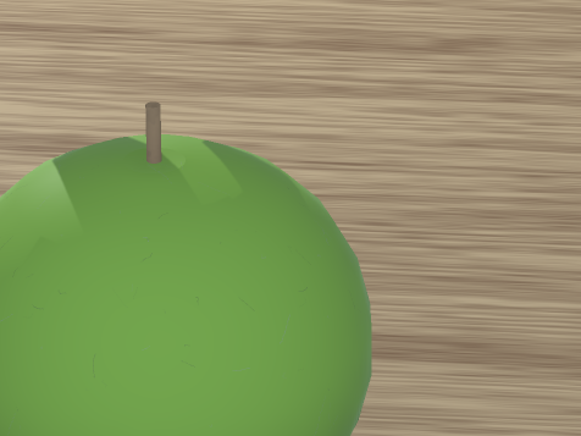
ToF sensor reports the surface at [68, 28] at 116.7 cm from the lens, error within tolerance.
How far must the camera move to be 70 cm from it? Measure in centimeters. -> Going by the figure you gave, it's 46.7 cm.
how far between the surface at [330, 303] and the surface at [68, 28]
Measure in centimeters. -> It comes to 28.1 cm.
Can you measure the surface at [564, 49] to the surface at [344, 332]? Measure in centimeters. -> Straight line: 26.4 cm.
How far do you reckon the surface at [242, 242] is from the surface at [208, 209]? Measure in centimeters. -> It comes to 1 cm.
